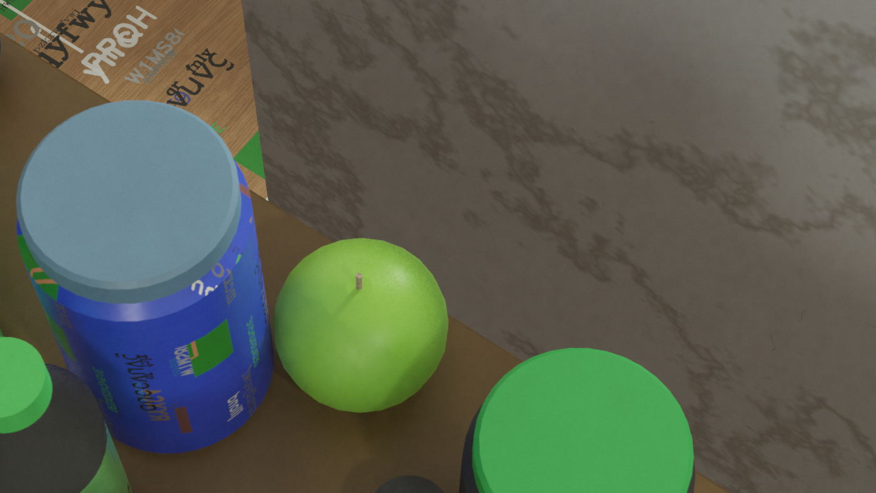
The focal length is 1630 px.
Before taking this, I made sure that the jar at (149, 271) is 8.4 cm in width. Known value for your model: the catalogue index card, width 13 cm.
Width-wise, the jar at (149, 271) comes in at 8.4 cm.
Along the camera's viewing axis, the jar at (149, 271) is 56.6 cm out.
